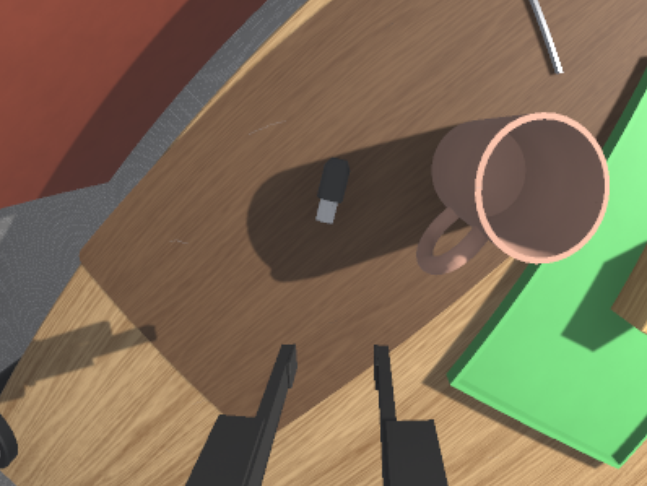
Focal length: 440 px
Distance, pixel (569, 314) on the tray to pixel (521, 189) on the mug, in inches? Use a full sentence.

As the crow flies, pixel (569, 314) on the tray to pixel (521, 189) on the mug is 4.4 inches.

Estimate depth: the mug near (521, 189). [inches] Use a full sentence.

The depth of the mug near (521, 189) is 11.3 inches.

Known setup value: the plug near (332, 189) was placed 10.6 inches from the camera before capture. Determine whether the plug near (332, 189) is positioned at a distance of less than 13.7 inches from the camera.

yes

